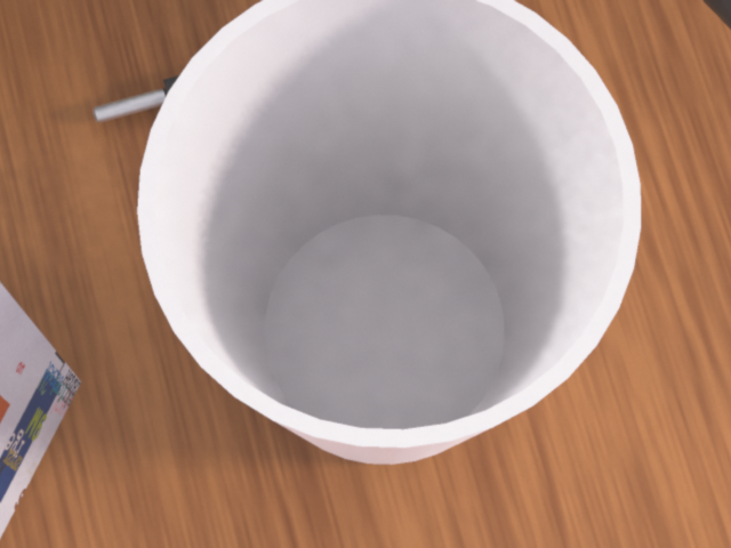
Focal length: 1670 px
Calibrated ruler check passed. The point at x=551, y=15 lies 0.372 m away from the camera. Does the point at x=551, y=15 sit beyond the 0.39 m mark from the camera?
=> no
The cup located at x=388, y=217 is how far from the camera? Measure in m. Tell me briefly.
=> That's 0.356 m.
